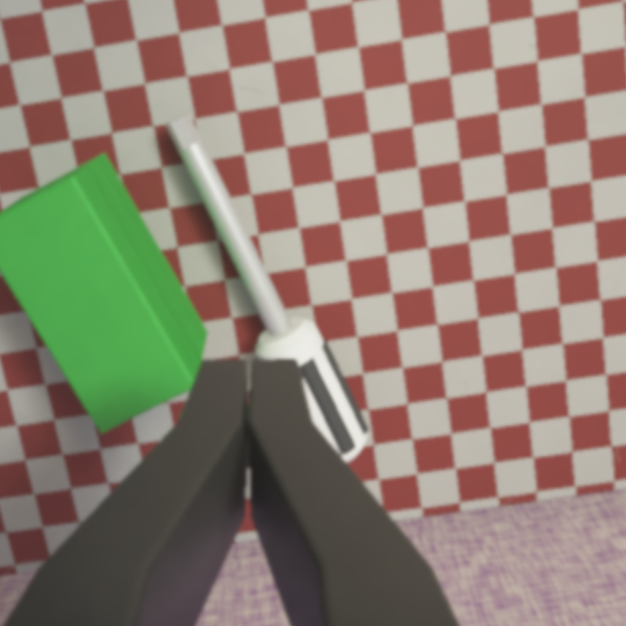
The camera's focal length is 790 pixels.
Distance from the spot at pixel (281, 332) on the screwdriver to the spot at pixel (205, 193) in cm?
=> 5.5
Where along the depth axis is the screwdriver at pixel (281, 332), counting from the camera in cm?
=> 27.6
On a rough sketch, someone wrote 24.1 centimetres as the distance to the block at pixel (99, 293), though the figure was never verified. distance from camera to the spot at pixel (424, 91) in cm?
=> 26.6
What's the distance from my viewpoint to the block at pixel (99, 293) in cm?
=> 23.5
